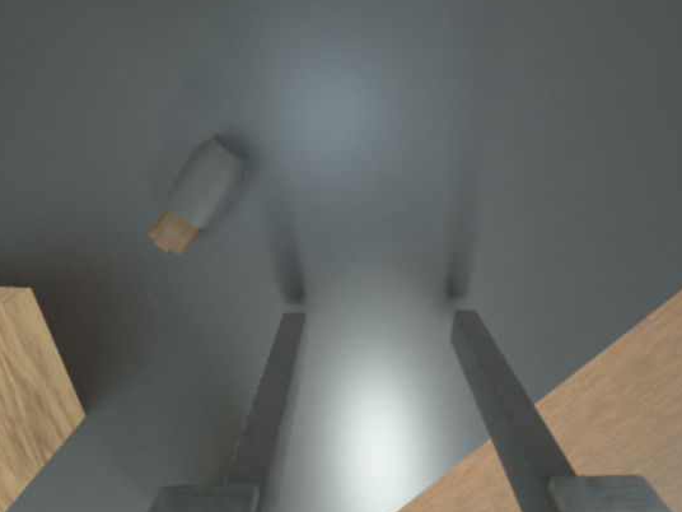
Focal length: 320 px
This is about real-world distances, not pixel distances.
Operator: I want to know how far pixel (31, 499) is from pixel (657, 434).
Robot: The straight-line distance between pixel (31, 499) and pixel (657, 434) is 2020 mm.
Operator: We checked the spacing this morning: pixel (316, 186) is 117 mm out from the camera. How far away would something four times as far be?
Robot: That would be 468 mm.
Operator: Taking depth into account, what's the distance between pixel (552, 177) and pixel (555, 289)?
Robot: A straight line from pixel (552, 177) to pixel (555, 289) would be 49 mm long.
